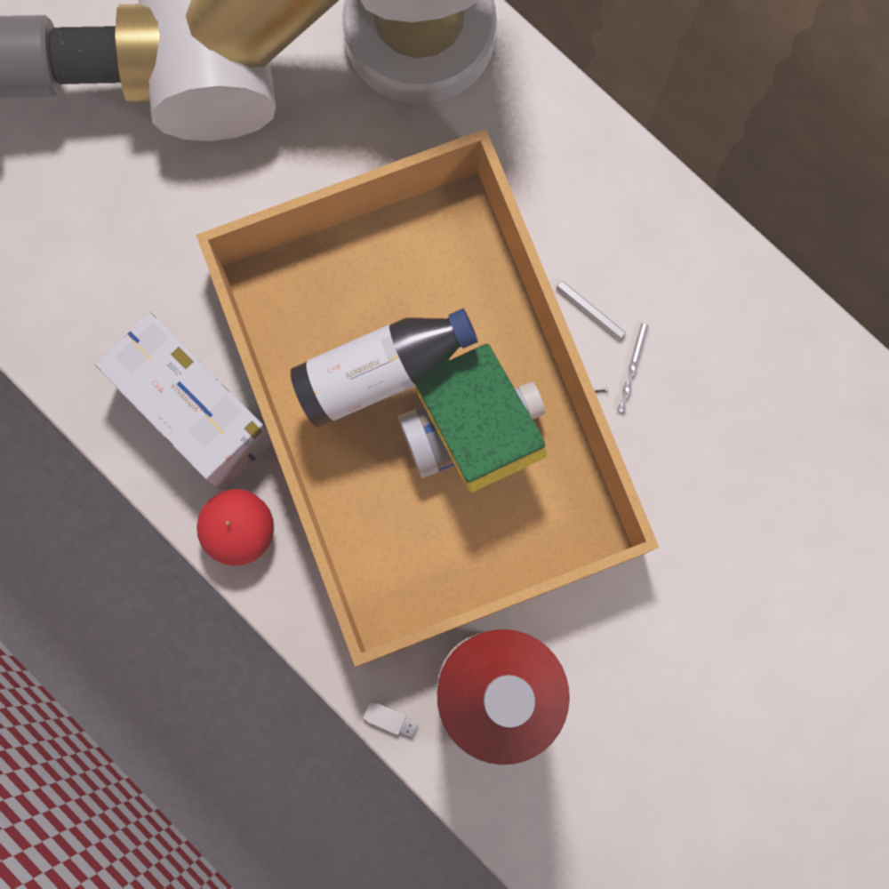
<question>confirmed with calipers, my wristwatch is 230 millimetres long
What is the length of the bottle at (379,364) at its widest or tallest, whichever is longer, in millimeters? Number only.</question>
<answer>150</answer>
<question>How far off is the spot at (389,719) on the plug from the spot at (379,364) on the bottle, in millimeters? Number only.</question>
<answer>299</answer>
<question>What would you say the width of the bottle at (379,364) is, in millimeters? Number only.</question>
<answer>51</answer>
